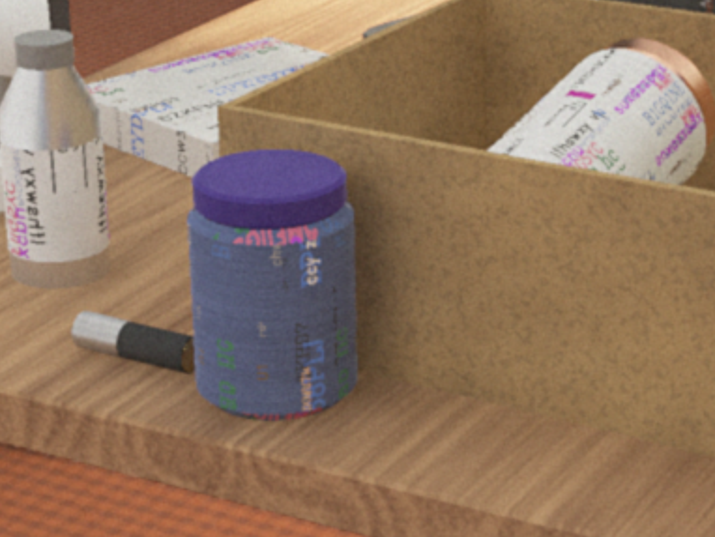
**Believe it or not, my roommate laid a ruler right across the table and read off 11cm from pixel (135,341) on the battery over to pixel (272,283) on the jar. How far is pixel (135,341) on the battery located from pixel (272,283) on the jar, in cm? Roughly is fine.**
11cm

